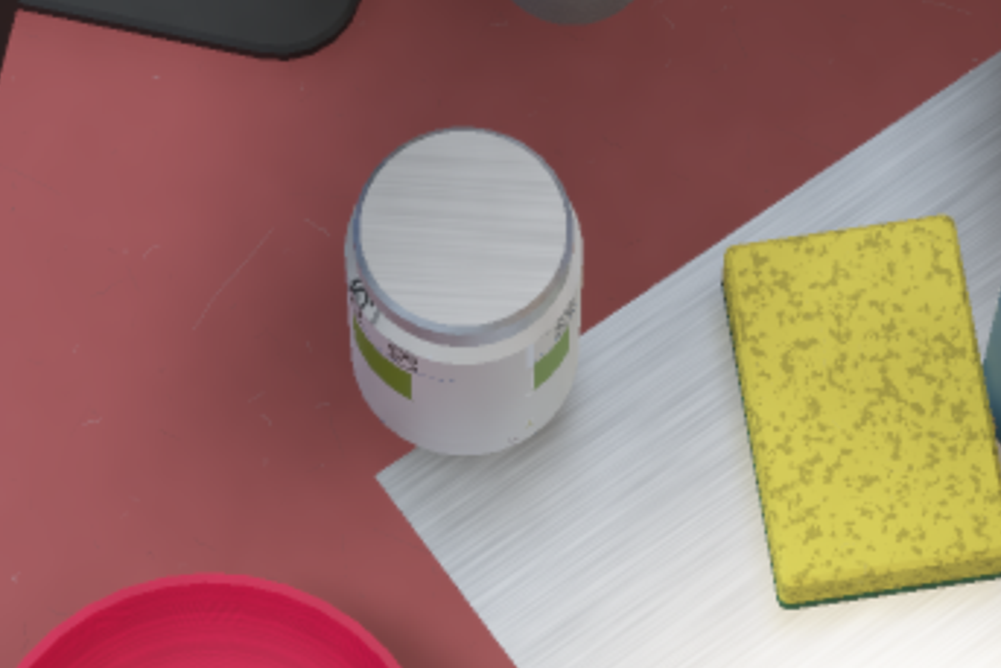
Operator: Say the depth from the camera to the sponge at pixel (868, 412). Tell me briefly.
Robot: Maybe 1.87m.
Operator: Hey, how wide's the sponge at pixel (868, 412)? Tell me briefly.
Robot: Somewhere near 0.07m.
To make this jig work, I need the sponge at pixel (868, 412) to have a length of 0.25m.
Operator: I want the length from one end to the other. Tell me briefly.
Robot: Approximately 0.11m.
